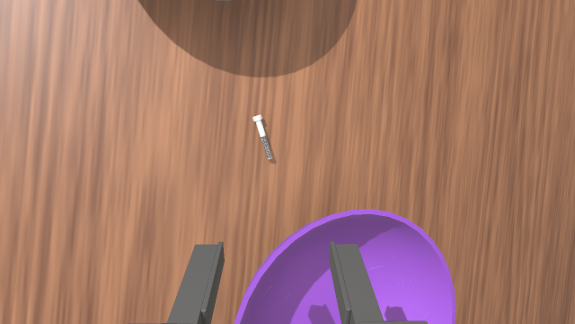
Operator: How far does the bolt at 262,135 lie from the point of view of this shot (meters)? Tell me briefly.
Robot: The depth is 0.214m.
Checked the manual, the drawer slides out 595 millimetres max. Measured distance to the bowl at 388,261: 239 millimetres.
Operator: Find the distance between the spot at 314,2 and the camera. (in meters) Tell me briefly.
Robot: It's 0.227m away.
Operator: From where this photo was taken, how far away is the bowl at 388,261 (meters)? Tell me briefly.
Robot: That's 0.239m.
